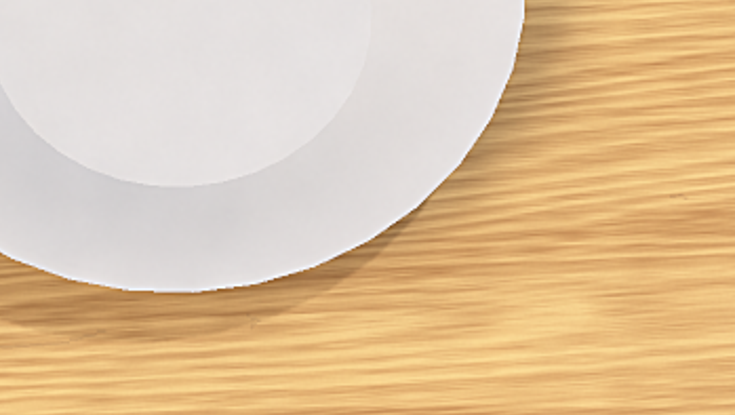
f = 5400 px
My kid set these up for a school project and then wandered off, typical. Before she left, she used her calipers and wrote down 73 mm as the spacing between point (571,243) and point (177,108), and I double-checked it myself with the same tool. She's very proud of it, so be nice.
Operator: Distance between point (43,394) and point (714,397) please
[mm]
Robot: 115 mm
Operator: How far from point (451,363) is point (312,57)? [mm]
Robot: 63 mm
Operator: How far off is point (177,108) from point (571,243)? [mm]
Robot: 73 mm
